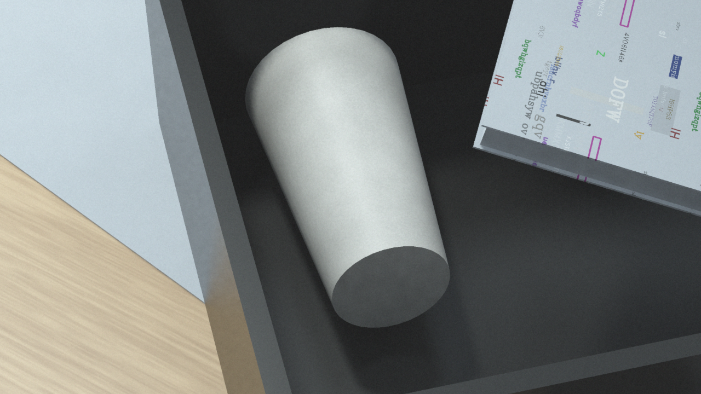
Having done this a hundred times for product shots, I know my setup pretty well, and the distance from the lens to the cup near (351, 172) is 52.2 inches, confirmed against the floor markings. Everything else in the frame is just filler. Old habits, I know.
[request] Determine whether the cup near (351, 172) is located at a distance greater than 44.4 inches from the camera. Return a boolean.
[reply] True
